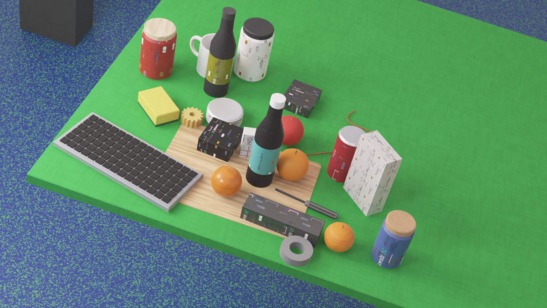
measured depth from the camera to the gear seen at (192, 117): 190 cm
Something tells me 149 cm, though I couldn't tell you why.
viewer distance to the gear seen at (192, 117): 190 cm
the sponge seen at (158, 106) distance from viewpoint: 189 cm
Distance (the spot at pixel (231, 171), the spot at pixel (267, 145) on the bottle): 9 cm
